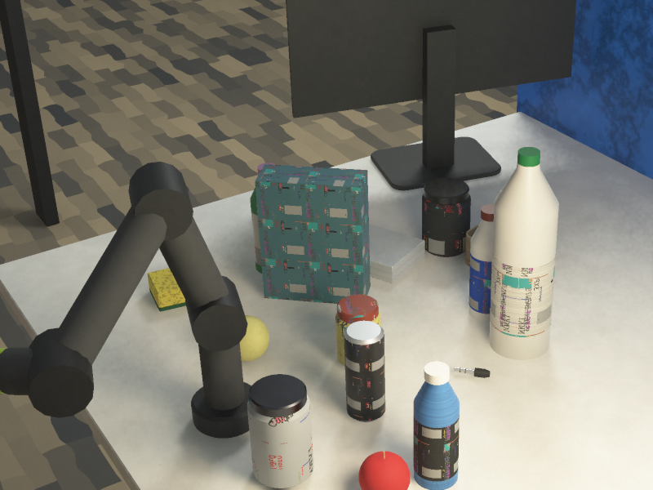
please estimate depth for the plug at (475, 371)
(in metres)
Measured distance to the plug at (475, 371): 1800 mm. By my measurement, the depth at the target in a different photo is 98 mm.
1.8 m.
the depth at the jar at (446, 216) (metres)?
2.08 m.
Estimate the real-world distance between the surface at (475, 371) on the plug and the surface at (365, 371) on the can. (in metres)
0.22 m.
